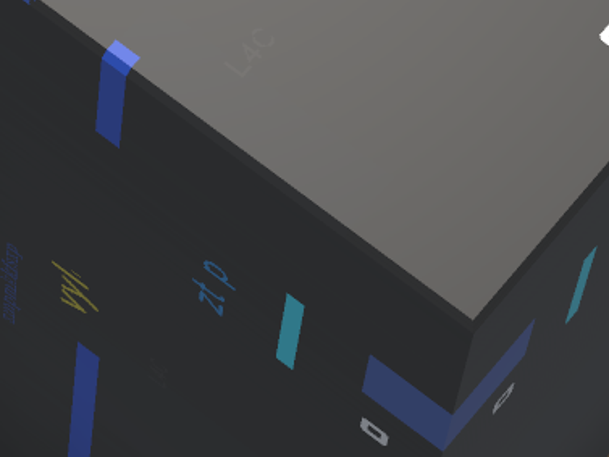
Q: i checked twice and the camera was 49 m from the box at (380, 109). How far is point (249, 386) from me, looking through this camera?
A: 53.5 cm.
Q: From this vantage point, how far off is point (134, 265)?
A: 53 cm.
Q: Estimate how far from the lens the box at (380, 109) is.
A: About 49.4 cm, going by the photo. Is 49 m a typo?
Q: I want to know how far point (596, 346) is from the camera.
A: 55.5 cm.
